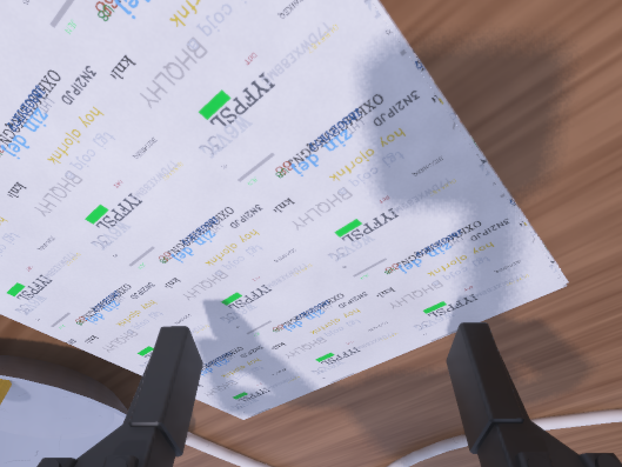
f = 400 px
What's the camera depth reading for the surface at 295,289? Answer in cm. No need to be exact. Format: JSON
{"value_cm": 14}
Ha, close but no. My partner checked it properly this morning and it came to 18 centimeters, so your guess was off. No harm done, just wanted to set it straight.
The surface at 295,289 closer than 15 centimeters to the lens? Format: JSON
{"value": false}
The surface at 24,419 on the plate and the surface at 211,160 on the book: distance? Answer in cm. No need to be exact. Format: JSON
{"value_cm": 28}
